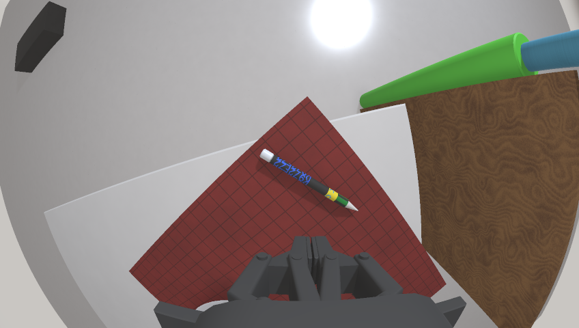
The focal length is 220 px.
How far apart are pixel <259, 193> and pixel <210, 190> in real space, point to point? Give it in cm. I'd say 5.8 centimetres.
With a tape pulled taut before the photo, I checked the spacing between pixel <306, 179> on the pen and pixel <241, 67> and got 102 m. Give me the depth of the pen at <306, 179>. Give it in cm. About 23 centimetres from the camera.
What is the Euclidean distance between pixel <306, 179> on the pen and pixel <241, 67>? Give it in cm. I think there's been a mix-up: it looks like 102 centimetres, not 102 m.
